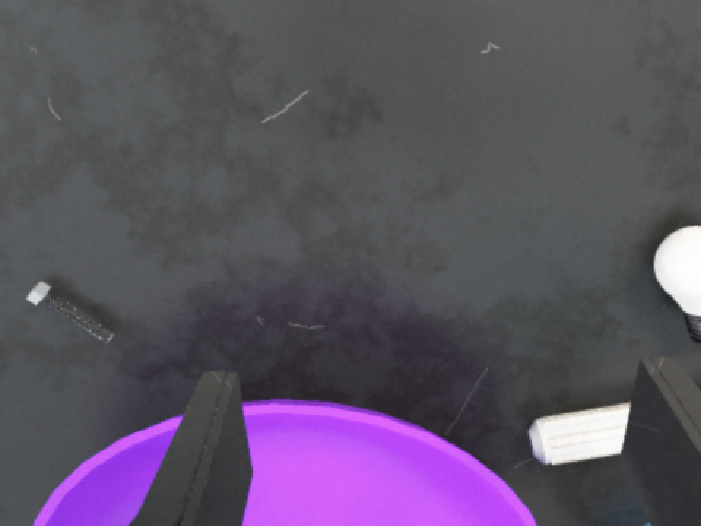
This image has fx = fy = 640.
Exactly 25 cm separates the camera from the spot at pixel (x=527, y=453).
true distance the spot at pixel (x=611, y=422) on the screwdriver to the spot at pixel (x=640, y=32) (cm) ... 13
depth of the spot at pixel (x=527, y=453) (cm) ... 25
